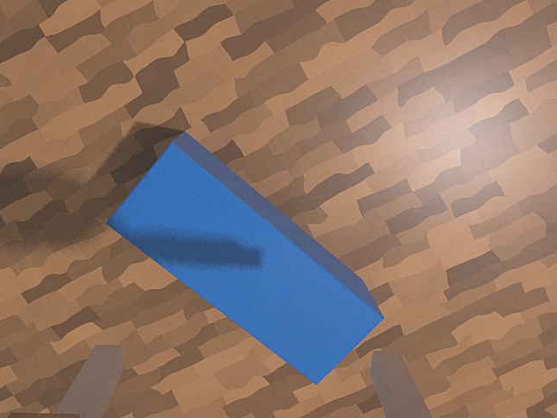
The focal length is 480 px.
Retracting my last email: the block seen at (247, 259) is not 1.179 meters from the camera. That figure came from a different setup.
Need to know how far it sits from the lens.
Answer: In camera coordinates, the block seen at (247, 259) has a depth of 0.259 meters.
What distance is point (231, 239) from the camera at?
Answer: Along the camera's viewing axis, point (231, 239) is 0.256 meters out.
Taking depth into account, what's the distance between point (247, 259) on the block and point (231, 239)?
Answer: Between point (247, 259) on the block and point (231, 239), the distance is 0.014 meters.
